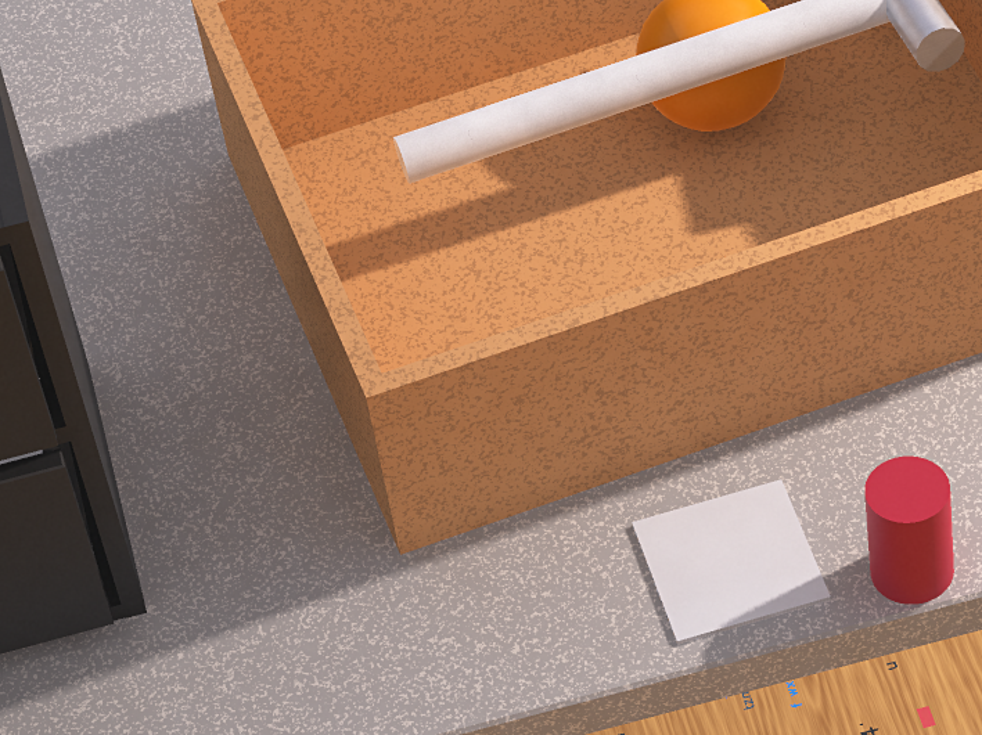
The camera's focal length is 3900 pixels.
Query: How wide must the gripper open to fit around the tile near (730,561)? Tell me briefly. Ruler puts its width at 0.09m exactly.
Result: 0.09m
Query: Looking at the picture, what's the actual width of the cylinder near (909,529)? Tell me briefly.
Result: 0.05m wide.
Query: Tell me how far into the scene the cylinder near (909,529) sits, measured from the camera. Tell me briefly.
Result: Depth: 2.13m.
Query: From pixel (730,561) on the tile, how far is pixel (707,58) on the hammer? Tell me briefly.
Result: Straight line: 0.32m.
